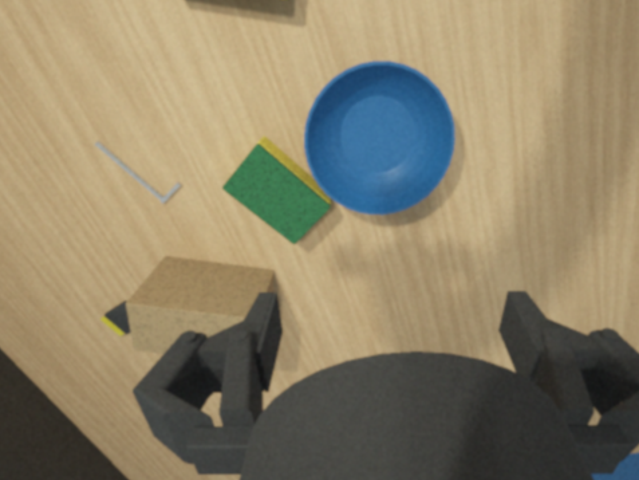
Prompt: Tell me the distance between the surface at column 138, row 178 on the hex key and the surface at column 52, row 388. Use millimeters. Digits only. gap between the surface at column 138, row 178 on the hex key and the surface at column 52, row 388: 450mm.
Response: 450

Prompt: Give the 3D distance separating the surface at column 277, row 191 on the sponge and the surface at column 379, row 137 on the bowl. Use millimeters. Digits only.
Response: 134

